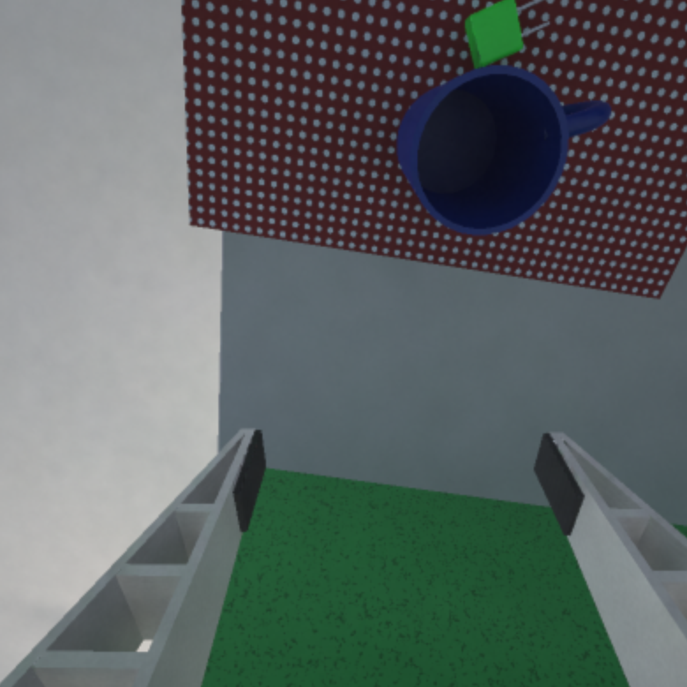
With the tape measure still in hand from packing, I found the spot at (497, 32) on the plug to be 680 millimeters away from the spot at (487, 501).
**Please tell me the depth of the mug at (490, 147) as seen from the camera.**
332 millimeters

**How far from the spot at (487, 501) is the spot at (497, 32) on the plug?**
680 millimeters

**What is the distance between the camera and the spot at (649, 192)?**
344 millimeters

